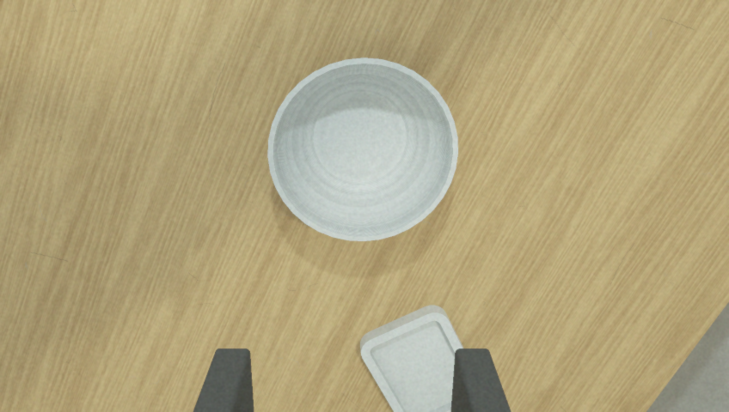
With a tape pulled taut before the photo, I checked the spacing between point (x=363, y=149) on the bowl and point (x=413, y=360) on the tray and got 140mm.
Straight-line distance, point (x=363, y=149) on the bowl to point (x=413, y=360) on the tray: 140mm.
